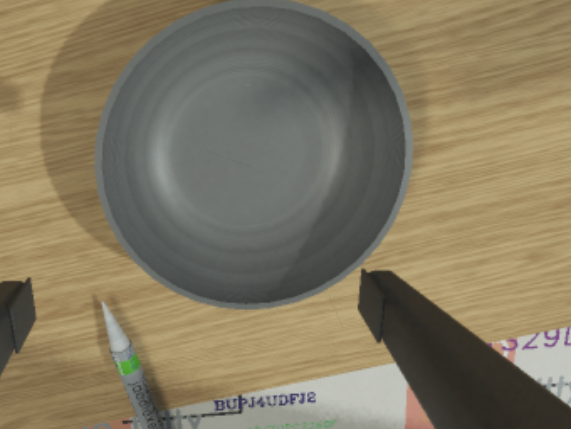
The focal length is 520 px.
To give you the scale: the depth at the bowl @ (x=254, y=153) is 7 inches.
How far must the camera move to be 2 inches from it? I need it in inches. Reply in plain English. That would be 5 inches.
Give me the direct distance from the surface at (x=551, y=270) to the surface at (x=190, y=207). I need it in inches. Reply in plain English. 5.4 inches
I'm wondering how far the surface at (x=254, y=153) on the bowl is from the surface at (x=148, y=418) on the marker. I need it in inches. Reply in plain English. 4.4 inches
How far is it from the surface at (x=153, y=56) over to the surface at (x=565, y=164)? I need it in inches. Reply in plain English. 5.8 inches
